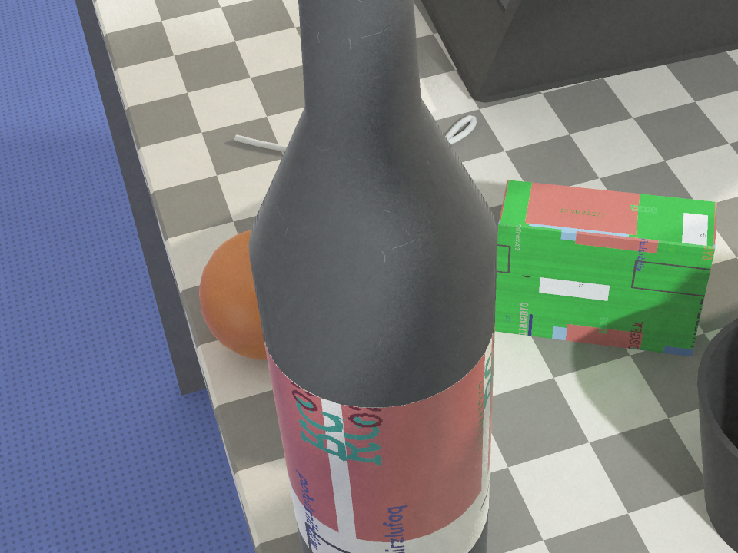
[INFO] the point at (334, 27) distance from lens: 30.4cm.
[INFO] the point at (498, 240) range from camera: 54.4cm.
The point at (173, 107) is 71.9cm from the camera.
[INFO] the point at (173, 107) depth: 71.9cm.
